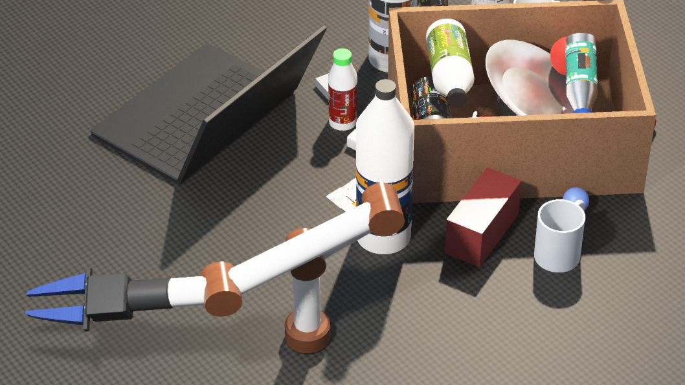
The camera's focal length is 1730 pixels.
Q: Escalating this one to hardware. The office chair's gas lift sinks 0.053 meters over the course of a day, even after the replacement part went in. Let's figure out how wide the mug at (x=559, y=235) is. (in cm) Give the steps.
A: Distance ~ 267.8 cm
Endpoints: (536, 233), (582, 237)
Span in the image = sqrt((582 - 536)**2 + (237 - 233)**2) = 46 px
Physical span = distance * span in the image / focal length = 267.8 * 46 / 1730 = 7.1 cm
